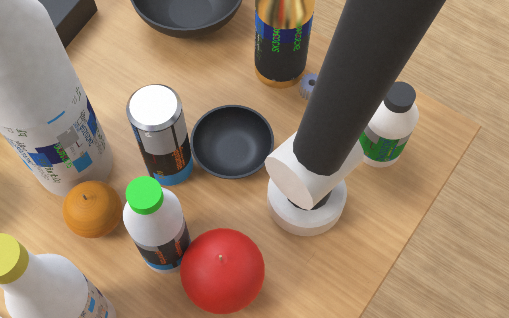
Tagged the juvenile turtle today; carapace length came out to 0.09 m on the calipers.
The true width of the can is 0.051 m.
